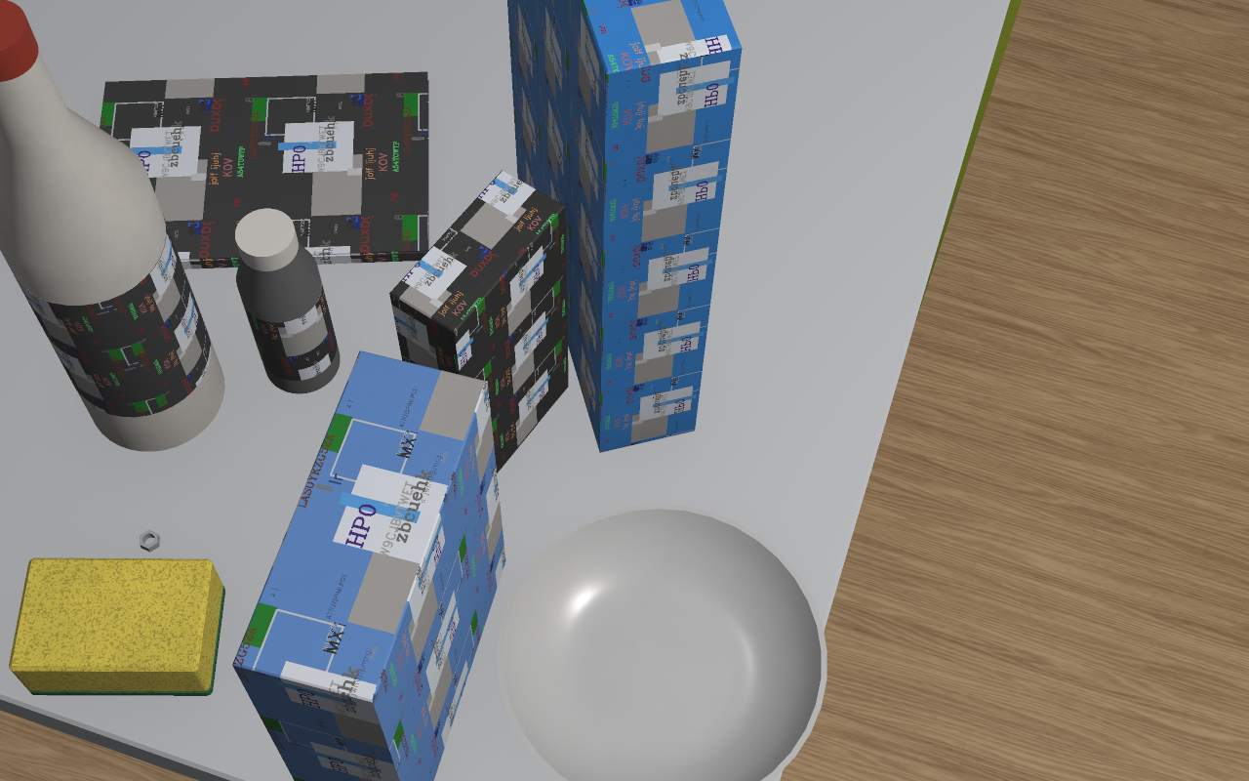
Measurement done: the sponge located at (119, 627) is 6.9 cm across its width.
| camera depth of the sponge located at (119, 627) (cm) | 81.7 |
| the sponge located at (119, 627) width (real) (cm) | 6.9 |
